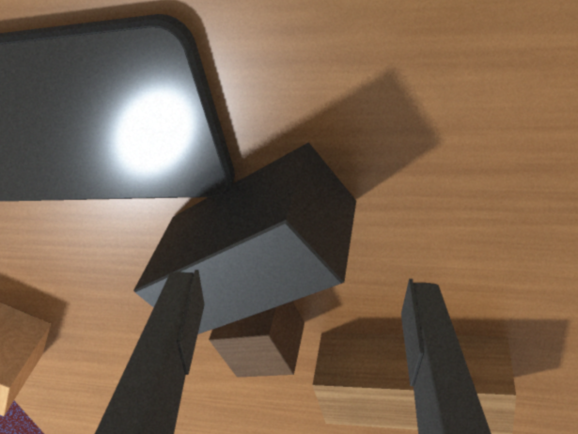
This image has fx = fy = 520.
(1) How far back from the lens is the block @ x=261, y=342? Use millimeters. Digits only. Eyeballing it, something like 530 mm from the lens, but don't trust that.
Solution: 246
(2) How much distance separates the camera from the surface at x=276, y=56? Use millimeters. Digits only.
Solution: 184
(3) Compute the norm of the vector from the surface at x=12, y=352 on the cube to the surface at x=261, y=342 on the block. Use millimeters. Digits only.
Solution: 170
